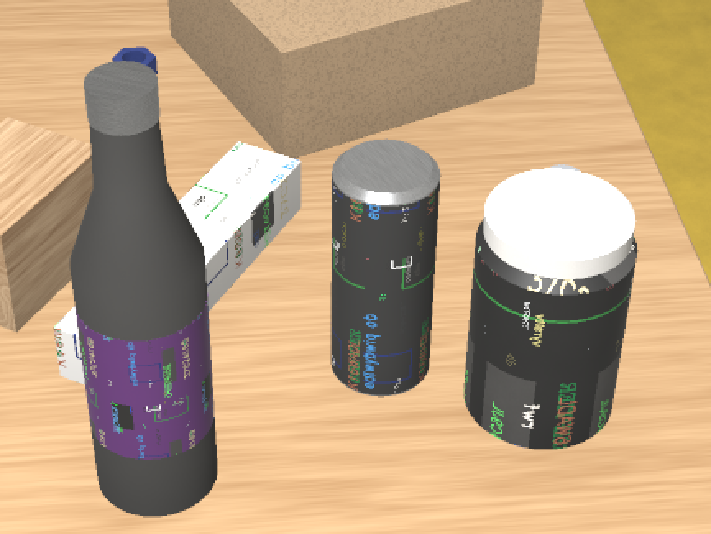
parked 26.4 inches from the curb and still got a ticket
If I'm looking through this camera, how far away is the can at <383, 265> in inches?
30.7 inches or so.
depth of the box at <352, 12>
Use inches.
Roughly 39 inches from the viewpoint.
